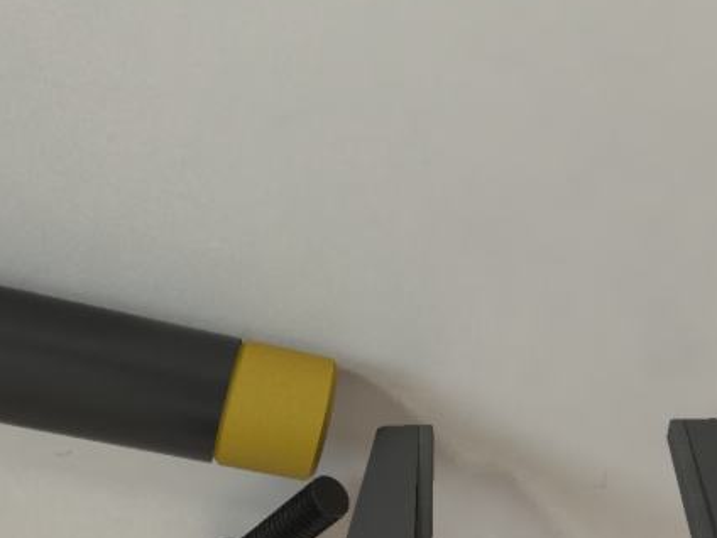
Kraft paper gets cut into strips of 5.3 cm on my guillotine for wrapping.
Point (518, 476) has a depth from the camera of 15.1 cm.
